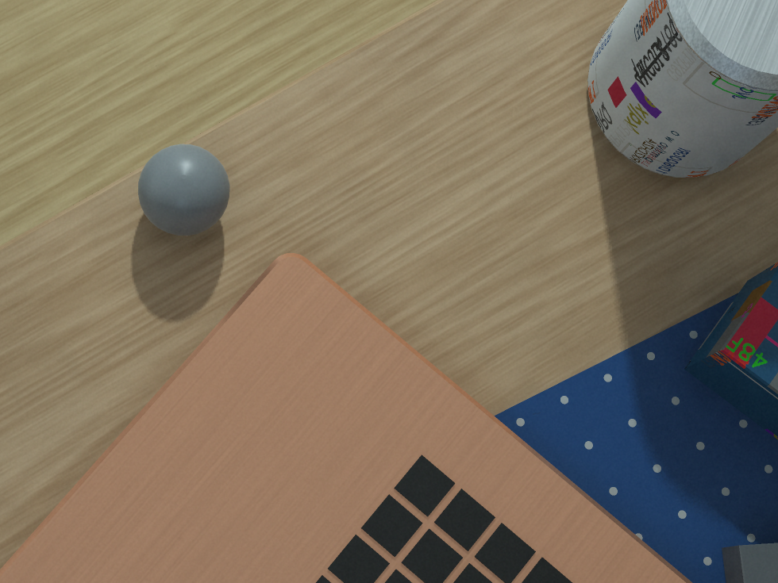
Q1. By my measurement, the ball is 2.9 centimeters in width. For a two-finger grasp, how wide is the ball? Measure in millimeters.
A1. 29

